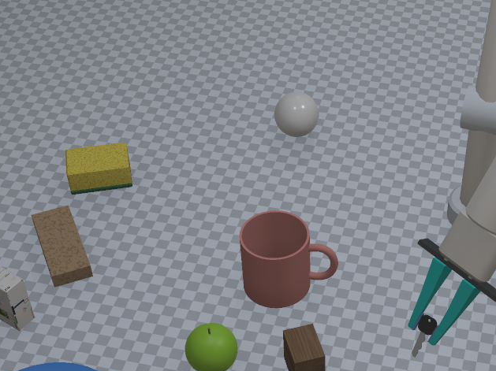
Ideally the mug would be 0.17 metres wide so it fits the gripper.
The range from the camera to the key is 1.132 metres.
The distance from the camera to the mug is 1.267 metres.
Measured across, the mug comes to 0.118 metres.
